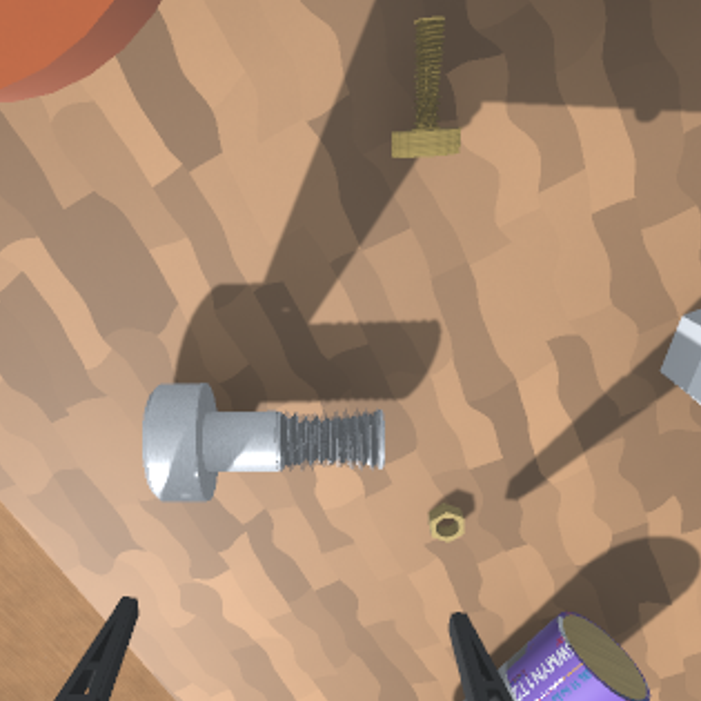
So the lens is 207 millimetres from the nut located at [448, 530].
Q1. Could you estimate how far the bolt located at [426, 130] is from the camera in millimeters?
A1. 157 millimetres from the camera.

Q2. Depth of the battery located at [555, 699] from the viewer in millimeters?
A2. 196 millimetres from the camera.

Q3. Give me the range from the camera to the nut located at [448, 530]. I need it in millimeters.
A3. 207 millimetres.

